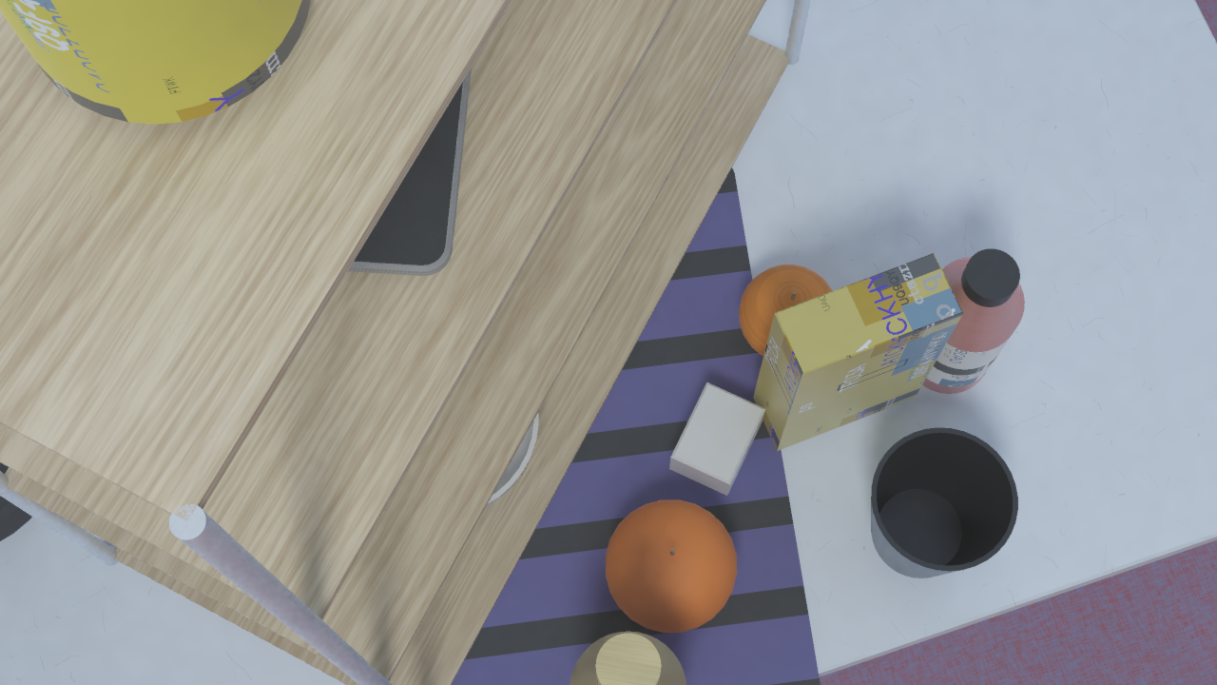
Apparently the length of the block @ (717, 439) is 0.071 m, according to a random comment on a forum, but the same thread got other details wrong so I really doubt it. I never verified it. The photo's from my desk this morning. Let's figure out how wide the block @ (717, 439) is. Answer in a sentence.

My estimate is 0.039 m.

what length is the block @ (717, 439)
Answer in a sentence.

It's about 0.056 m long.

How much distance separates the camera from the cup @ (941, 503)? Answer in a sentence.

Its depth is about 1.021 m.

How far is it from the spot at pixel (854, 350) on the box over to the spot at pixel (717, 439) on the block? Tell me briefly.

About 0.145 m.

